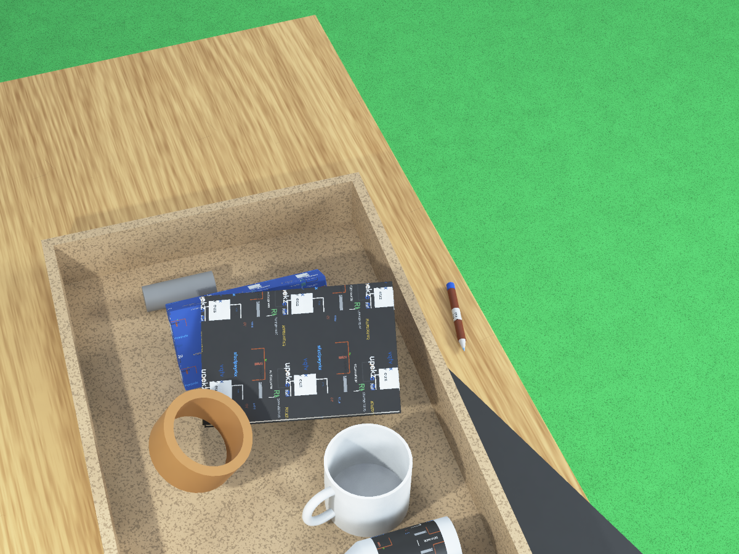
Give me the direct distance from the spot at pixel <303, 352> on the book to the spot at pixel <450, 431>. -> Roughly 19 centimetres
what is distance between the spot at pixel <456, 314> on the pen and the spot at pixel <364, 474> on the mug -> Roughly 25 centimetres
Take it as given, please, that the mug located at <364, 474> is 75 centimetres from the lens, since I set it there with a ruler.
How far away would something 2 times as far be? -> 150 centimetres
